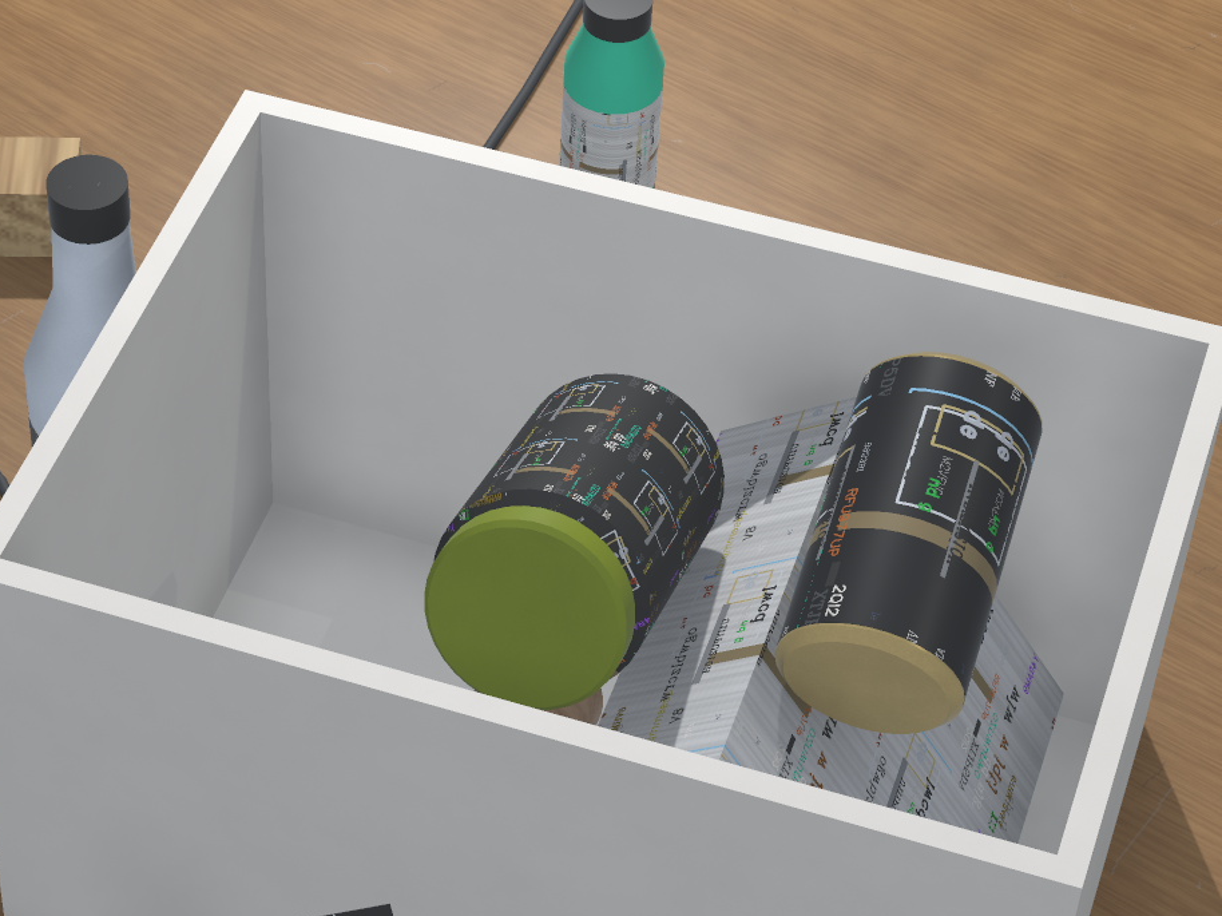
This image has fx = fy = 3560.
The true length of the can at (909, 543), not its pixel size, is 0.13 metres.
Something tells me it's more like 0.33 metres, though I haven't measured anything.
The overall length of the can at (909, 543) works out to 0.13 metres.
